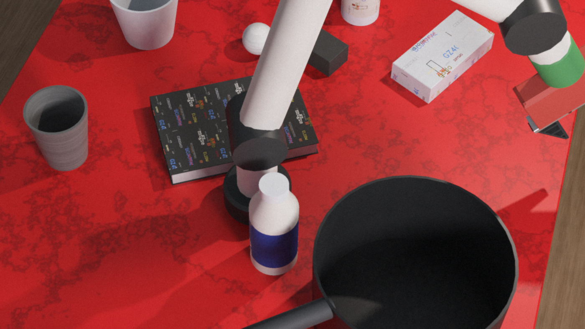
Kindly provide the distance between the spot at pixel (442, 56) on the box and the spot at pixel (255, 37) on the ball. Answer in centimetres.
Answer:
Approx. 22.8 cm.
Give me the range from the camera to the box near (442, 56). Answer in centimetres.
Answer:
Approx. 134.9 cm.
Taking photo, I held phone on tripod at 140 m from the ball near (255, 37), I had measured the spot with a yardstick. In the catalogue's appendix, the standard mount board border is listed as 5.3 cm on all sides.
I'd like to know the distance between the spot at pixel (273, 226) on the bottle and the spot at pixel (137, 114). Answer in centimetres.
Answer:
Approx. 29.1 cm.
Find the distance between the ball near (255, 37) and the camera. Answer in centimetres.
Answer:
140 m can't be right. It looks like about 135.4 cm.
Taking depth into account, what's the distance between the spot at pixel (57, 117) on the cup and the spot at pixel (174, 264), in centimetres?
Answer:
Approx. 22.7 cm.
